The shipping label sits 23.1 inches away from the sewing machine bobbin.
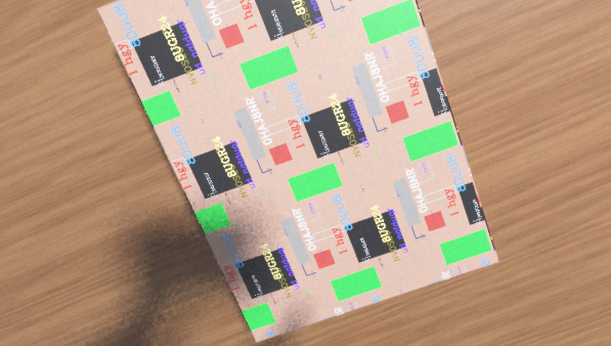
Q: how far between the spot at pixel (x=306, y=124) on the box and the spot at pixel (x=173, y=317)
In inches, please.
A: 7
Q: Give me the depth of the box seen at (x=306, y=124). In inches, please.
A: 10.5
